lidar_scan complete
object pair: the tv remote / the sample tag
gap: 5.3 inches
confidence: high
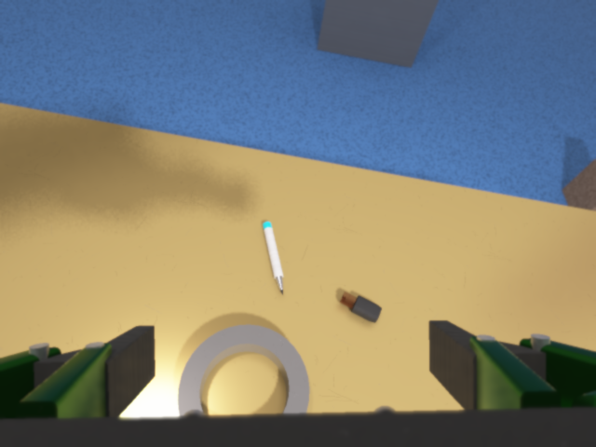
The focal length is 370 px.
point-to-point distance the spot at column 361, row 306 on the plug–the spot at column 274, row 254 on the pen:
4.4 inches
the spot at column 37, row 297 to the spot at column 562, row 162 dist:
81.3 inches
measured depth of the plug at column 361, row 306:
15.1 inches
